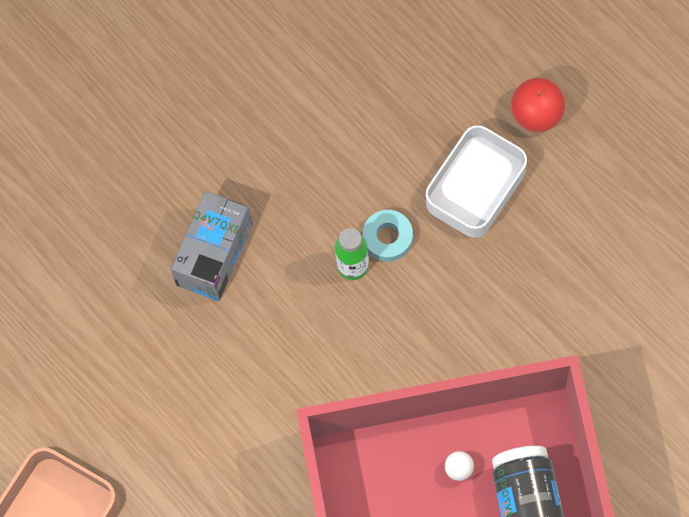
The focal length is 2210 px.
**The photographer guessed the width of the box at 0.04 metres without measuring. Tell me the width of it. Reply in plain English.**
About 0.08 metres.

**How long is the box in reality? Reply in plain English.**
Around 0.14 metres, longest side.

